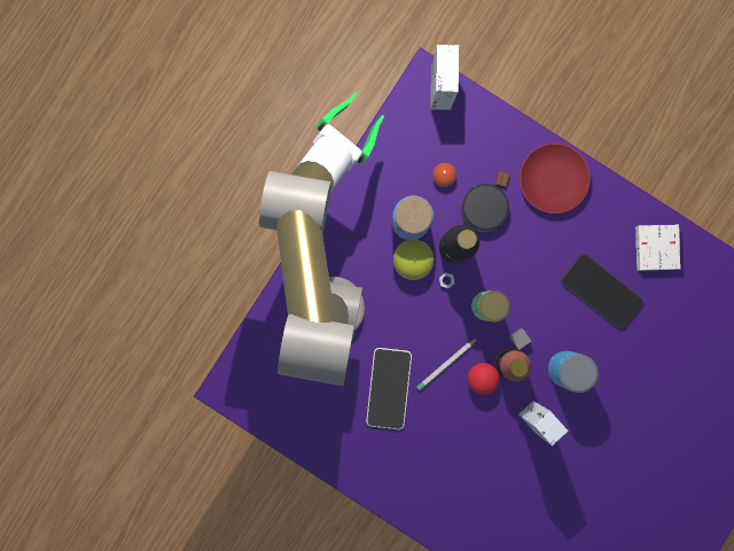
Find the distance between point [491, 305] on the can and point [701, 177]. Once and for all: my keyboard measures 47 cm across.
111 cm.
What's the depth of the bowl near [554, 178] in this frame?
191 cm.
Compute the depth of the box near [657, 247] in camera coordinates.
188 cm.
